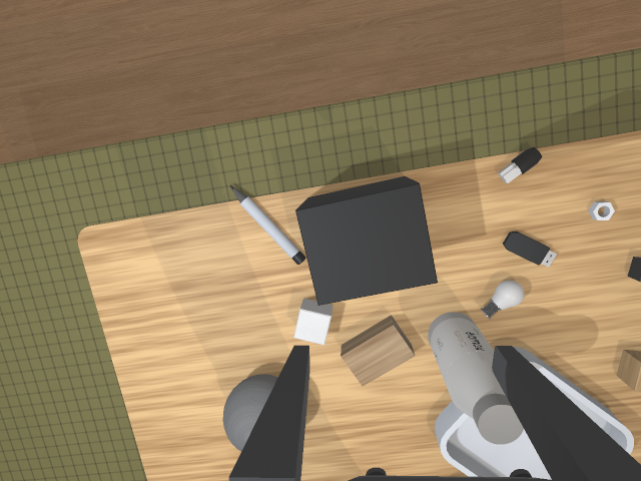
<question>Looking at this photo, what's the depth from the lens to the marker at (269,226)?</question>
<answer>~0.397 m.</answer>
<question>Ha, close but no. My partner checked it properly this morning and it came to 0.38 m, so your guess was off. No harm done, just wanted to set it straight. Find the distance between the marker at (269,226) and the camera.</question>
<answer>0.38 m.</answer>
